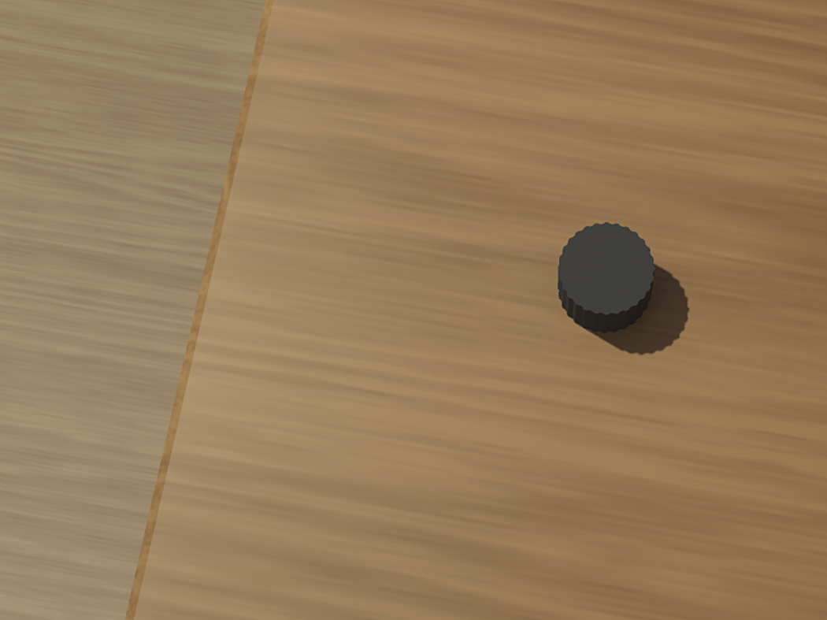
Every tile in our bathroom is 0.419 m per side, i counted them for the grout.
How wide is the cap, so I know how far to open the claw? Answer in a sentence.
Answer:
In reality, the cap is 0.017 m wide.
